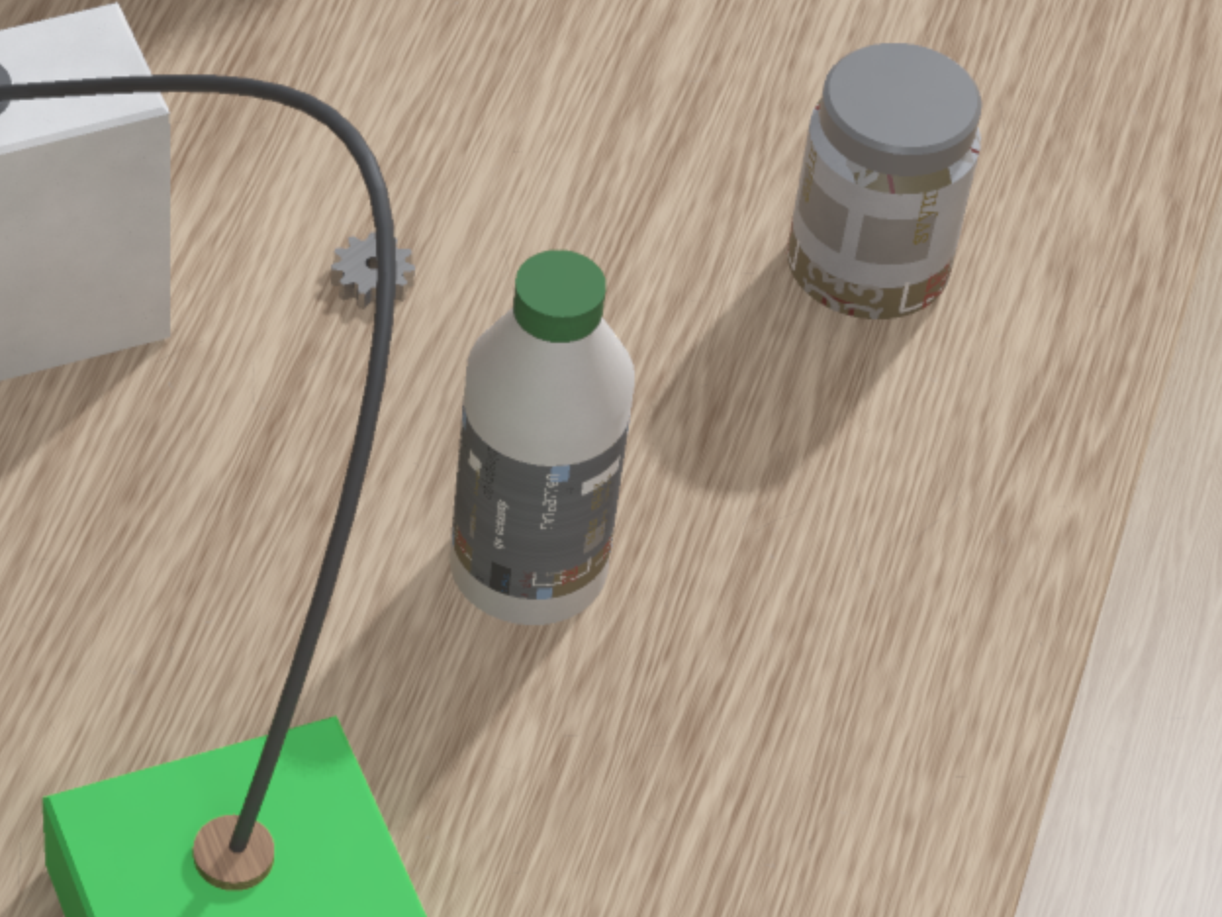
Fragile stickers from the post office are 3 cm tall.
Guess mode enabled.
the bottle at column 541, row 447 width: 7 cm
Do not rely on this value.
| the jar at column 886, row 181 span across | 6 cm |
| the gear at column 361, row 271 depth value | 144 cm |
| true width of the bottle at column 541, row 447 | 6 cm |
